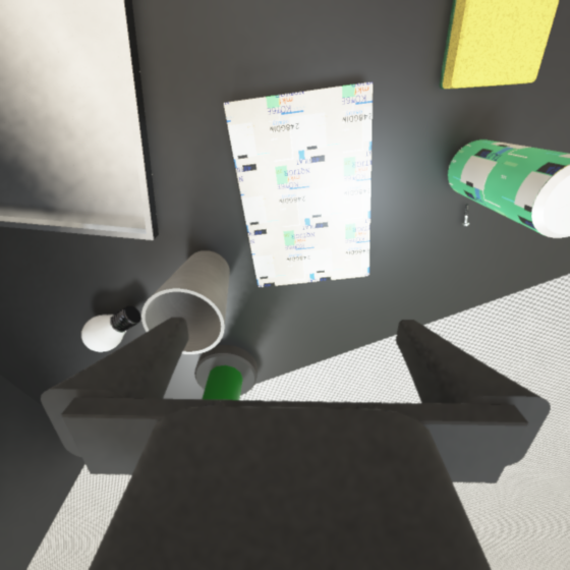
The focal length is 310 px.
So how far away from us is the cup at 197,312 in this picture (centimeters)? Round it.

35

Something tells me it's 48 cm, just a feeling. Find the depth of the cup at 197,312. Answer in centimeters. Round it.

35

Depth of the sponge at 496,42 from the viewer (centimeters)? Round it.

25

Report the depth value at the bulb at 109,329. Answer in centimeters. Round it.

38

